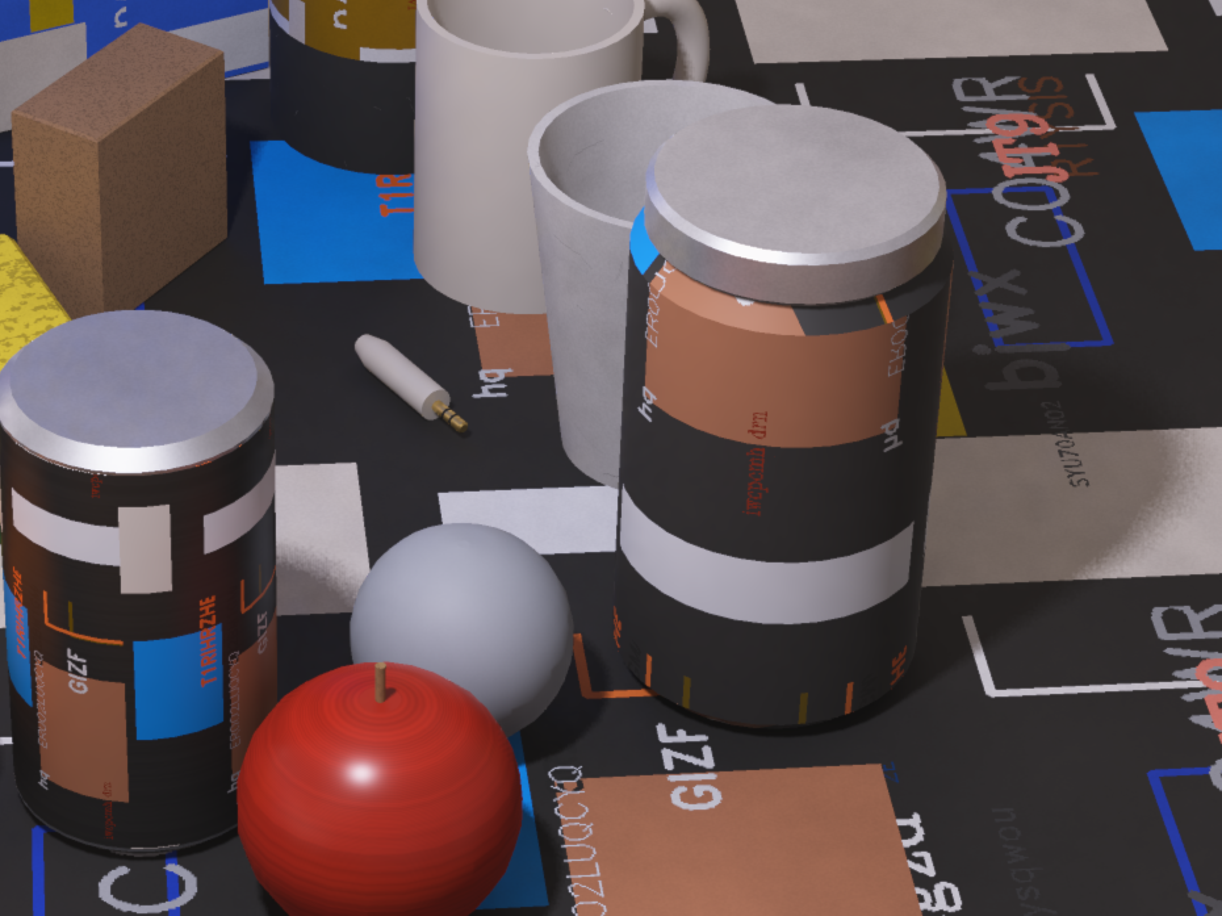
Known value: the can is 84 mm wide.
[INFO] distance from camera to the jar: 1326 mm
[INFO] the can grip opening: 84 mm
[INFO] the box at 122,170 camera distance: 1564 mm
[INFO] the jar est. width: 102 mm
